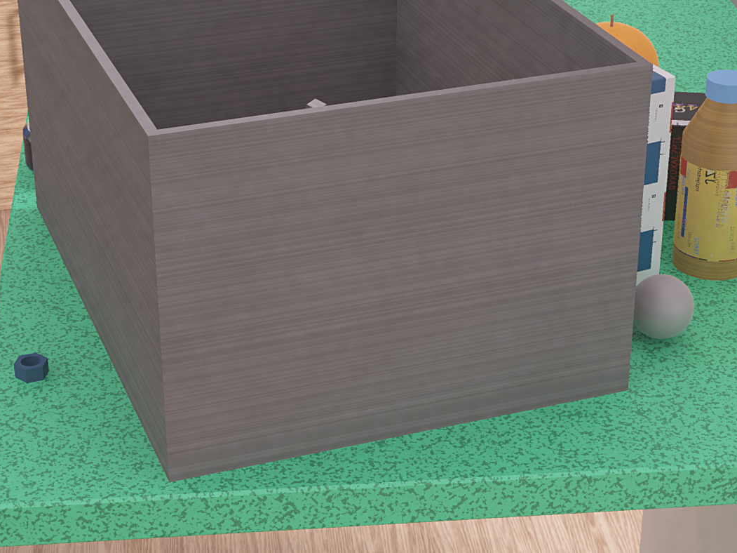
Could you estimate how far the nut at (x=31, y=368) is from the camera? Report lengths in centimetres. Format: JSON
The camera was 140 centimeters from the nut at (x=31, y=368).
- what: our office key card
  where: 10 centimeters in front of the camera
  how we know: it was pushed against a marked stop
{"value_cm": 140}

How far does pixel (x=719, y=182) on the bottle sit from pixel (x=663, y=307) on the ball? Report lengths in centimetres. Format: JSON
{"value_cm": 14.2}

